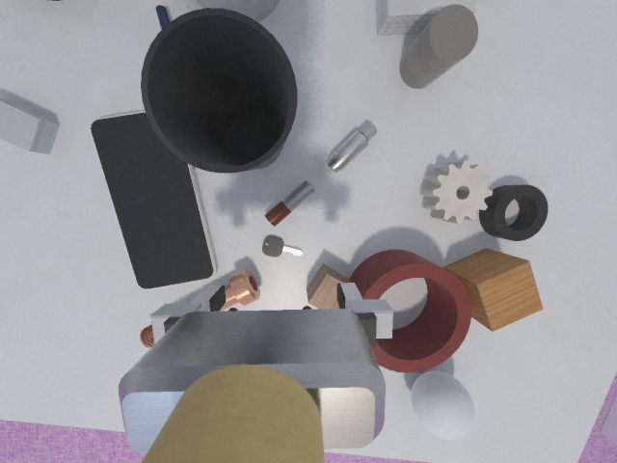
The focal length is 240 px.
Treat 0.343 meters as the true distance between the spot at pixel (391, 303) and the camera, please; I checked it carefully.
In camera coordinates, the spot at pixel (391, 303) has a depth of 0.343 meters.
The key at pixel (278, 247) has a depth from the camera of 0.315 meters.
